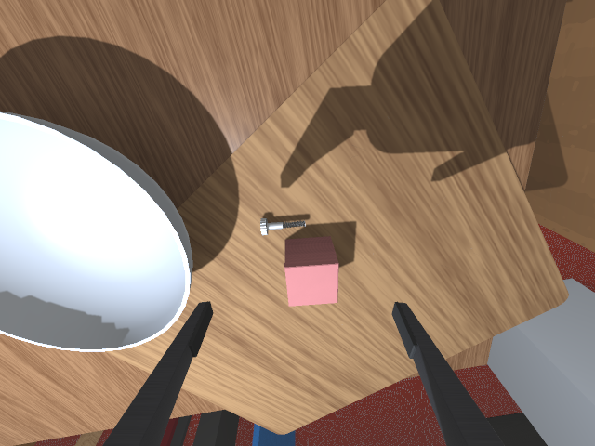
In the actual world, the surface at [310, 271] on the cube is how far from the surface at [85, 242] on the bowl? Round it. Around 0.2 m, point to point.
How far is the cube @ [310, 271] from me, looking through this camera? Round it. Somewhere near 0.19 m.
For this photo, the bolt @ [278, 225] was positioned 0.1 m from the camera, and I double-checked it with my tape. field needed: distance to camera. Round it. 0.1 m, going by the figure you gave.
